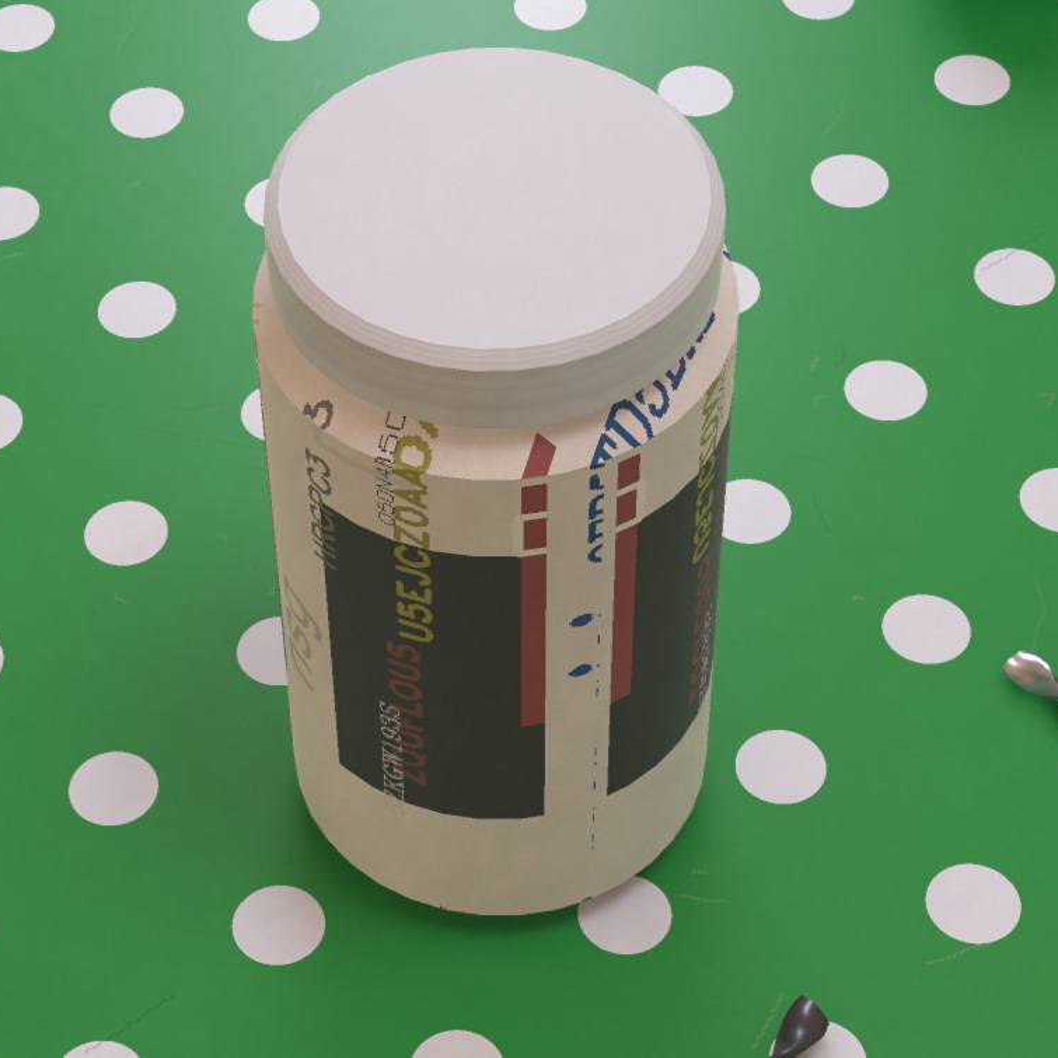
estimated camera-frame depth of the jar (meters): 0.402
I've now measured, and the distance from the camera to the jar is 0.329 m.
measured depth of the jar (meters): 0.329
